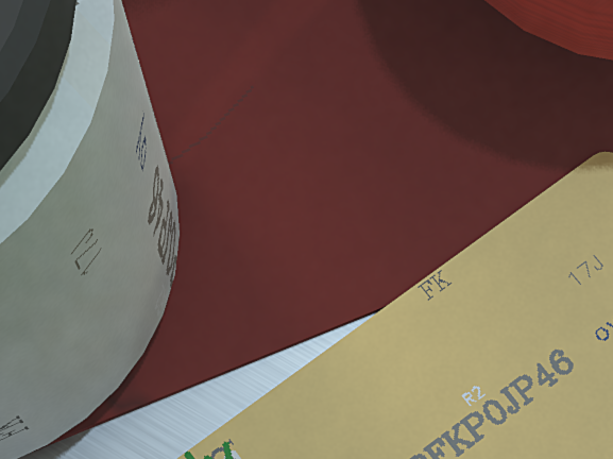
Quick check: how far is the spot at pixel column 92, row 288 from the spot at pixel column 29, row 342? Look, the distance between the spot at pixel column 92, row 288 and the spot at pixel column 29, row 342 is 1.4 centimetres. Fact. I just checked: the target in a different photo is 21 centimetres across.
1.4 centimetres

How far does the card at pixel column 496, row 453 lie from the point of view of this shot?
32.8 centimetres

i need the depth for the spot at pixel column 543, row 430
32.9 centimetres

